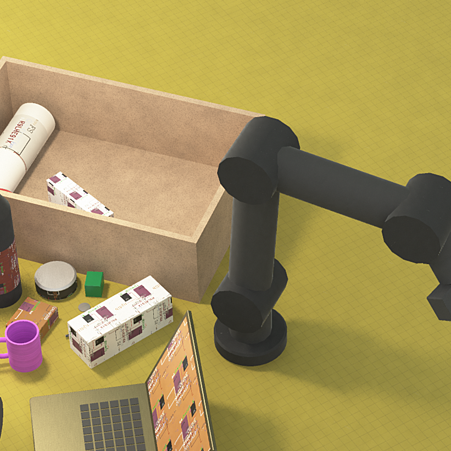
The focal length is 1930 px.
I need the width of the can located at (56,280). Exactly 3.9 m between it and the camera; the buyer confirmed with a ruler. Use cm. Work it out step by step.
Depth ≈ 390.0 cm, as given
Edges: (34, 280), (77, 280)
Span in the image = 77 − 34 = 43 px
Real span = depth × span in the image / focal length = 390.0 × 43 / 1930 = 8.7 cm
